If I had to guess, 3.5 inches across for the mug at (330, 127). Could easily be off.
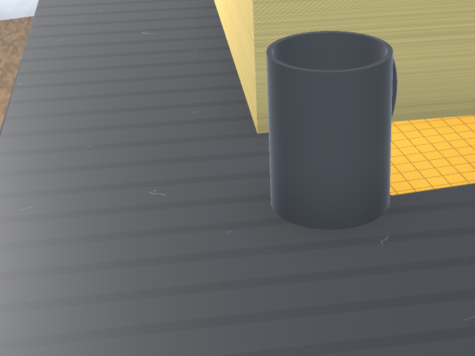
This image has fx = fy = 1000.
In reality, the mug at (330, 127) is 2.6 inches wide.
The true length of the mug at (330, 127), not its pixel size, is 4.5 inches.
